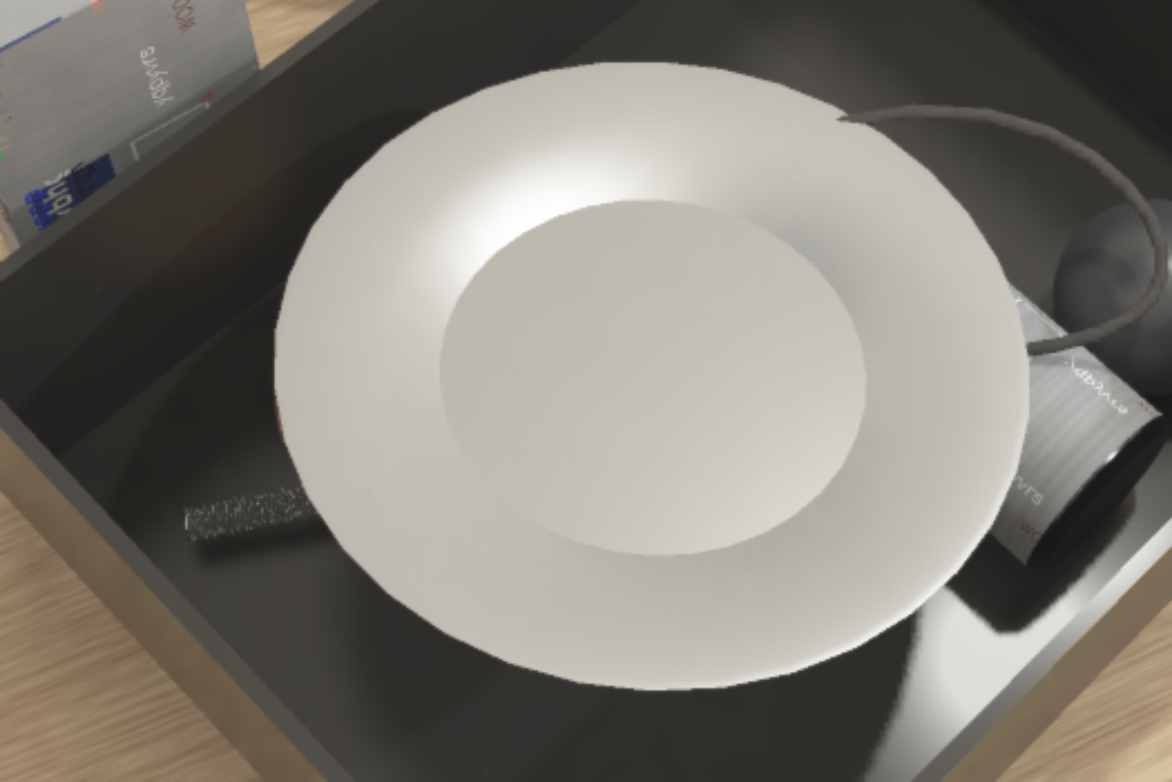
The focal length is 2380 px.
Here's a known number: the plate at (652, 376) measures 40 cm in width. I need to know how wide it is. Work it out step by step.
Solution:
Actual span = 40.0 cm (as stated)
There's nothing to calculate: the width is 40.0 cm.
